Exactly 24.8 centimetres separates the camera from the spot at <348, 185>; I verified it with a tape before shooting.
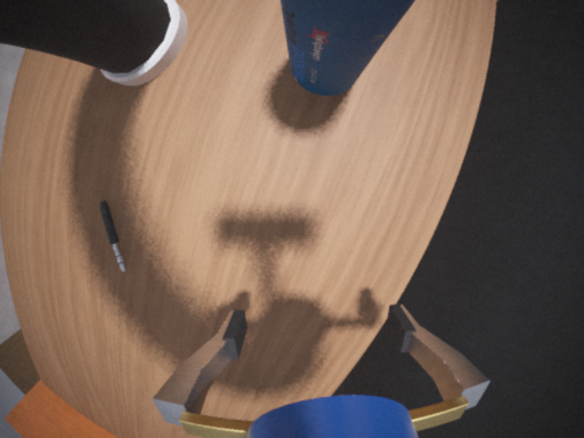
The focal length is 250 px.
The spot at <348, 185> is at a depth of 24.8 centimetres.
